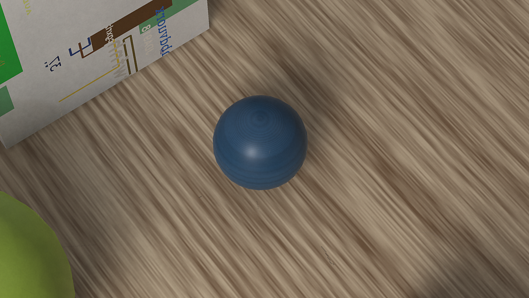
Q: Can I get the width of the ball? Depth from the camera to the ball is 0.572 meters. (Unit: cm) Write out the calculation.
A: Depth ≈ 57.2 cm (from the question)
Opposite edges: (213, 145), (307, 139)
Size in pixels = sqrt((307 - 213)^2 + (145 - 139)^2) = 94 px
Focal length ≈ 1220 px
Physical size = depth * size in pixels / focal length = 57.2 * 94 / 1220 = 4.4 cm
